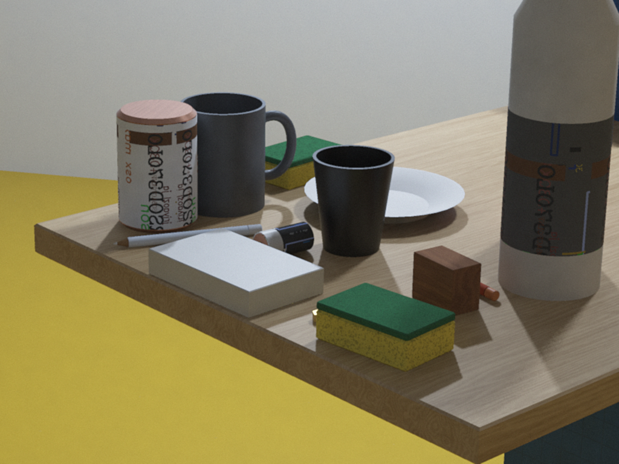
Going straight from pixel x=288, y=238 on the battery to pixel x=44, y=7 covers 2.8 m.
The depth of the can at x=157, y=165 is 1.5 m.
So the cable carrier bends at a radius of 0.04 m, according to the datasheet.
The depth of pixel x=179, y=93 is 4.1 m.
